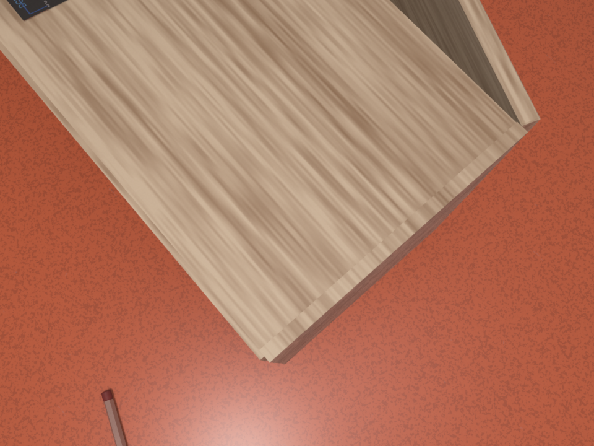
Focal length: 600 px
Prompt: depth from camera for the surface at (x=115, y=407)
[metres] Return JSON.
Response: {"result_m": 0.64}

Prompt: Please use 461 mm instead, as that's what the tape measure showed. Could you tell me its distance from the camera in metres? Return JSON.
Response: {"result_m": 0.461}

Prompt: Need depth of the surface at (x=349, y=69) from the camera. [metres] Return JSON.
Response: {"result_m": 0.296}

